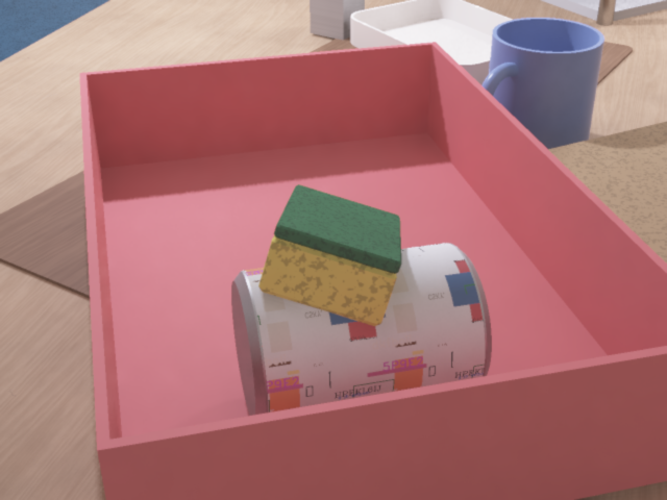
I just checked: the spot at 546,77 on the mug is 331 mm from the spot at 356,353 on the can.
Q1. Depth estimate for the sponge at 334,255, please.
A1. 397 mm

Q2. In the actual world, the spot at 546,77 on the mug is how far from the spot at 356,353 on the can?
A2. 331 mm

